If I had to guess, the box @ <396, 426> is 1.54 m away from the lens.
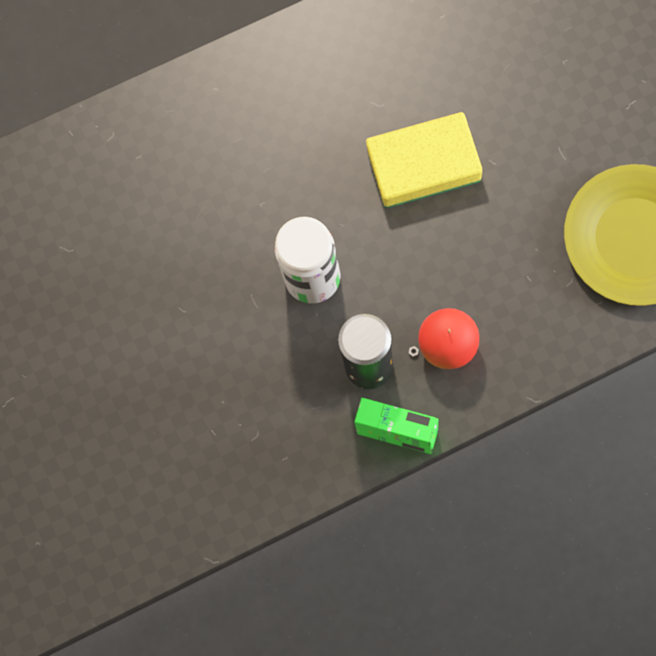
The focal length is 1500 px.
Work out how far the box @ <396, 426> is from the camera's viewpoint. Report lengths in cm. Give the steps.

True size ≈ 8.5 cm
Endpoints: (356, 415), (435, 436)
Apparent size = sqrt((435 - 356)^2 + (436 - 415)^2) = 82 px
Depth = focal length * true size / apparent size = 1500 * 8.5 / 82 = 155.5 cm
